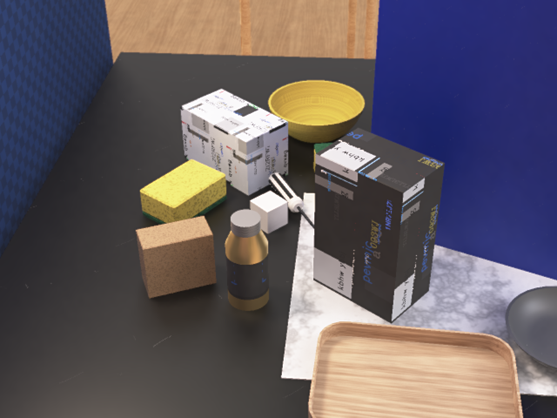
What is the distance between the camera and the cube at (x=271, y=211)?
Roughly 37.6 inches.

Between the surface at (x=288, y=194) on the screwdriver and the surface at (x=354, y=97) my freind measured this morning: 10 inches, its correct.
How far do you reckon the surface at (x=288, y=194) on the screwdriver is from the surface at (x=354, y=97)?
Straight line: 10 inches.

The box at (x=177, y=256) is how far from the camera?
36.8 inches.

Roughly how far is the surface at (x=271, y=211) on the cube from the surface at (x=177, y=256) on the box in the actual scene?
6.2 inches

